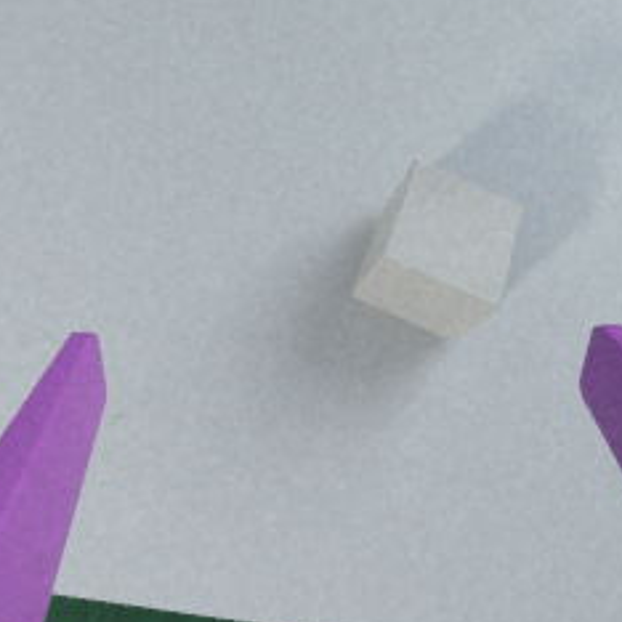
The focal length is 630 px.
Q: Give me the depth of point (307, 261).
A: 195 mm.
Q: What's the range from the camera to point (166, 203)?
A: 191 mm.
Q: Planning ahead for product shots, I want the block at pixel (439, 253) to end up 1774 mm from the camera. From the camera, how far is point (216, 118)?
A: 203 mm.
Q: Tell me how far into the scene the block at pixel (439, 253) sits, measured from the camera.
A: 166 mm.
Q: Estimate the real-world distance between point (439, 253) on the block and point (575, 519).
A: 83 mm.
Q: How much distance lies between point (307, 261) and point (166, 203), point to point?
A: 48 mm.
